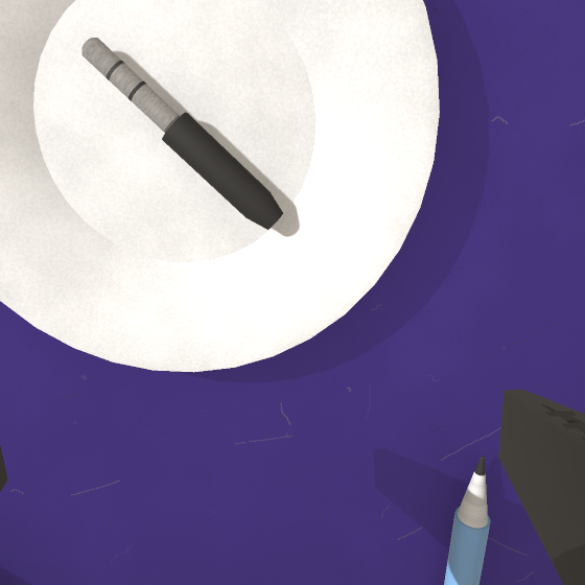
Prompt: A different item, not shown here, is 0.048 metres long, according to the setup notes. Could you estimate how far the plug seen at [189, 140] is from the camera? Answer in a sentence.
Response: The camera sees the plug seen at [189, 140] at a depth of 0.141 metres.

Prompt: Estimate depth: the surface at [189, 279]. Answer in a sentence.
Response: The z-distance from the camera to the surface at [189, 279] is 0.161 metres.

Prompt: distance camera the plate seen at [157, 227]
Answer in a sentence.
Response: The camera depth at the plate seen at [157, 227] is 0.159 metres.

